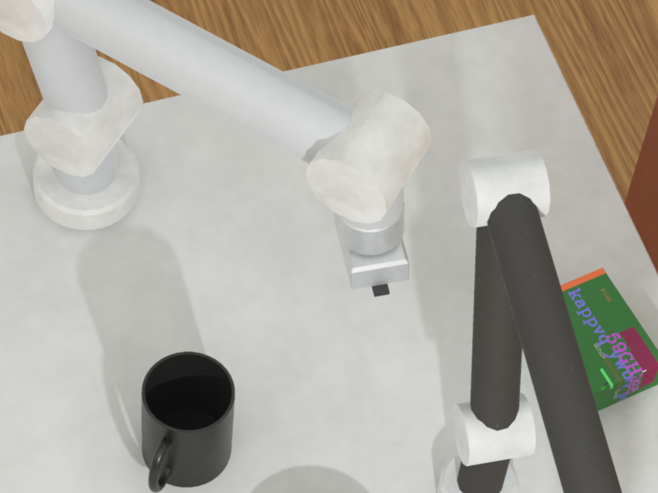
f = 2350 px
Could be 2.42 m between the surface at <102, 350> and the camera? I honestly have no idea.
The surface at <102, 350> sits 2.4 m from the camera.
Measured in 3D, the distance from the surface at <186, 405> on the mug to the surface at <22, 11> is 0.43 m.
